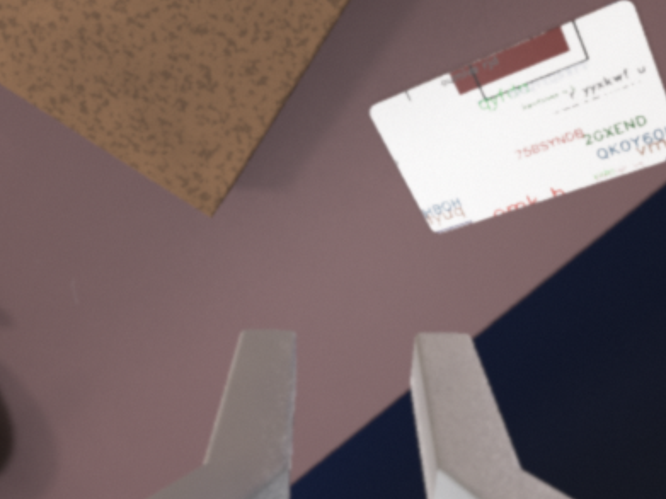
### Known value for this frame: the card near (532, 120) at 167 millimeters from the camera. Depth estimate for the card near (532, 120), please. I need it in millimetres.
The depth is 167 millimeters.

